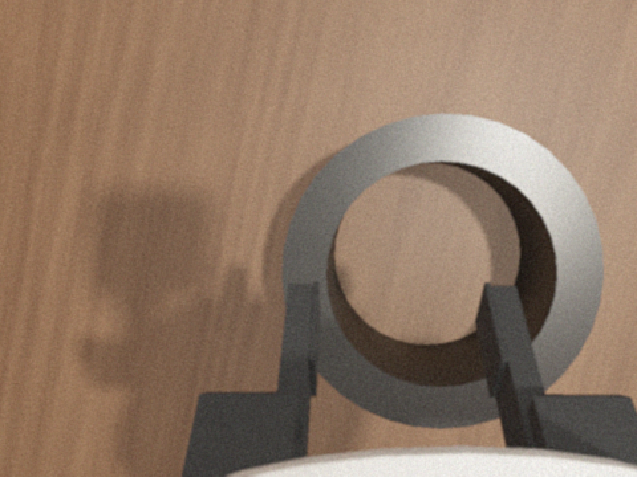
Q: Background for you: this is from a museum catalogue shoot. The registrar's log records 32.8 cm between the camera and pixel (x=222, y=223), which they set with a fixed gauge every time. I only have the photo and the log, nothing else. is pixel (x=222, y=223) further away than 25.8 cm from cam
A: yep
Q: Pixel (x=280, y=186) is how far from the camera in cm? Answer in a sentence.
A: The depth is 32.2 cm.
